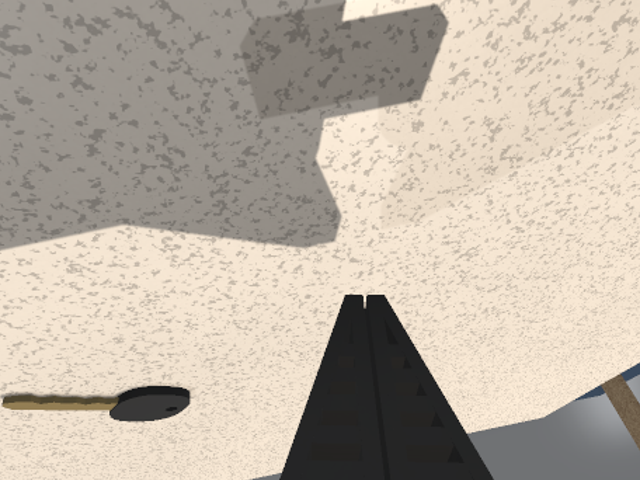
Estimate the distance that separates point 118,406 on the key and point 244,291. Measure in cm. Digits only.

6.7

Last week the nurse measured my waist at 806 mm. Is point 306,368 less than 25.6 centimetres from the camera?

yep

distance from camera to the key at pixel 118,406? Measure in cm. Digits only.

14.2

